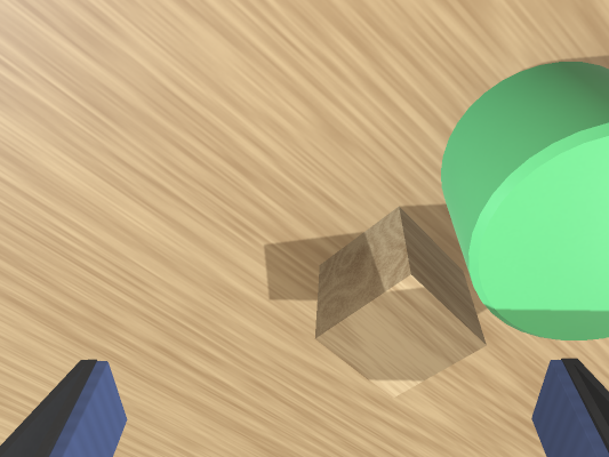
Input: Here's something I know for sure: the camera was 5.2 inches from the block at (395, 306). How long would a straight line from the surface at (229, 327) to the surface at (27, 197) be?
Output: approximately 3 inches
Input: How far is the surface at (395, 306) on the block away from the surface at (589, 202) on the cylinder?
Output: approximately 2.1 inches
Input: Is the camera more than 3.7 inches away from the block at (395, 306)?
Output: yes
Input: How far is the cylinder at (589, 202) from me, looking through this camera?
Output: approximately 4 inches
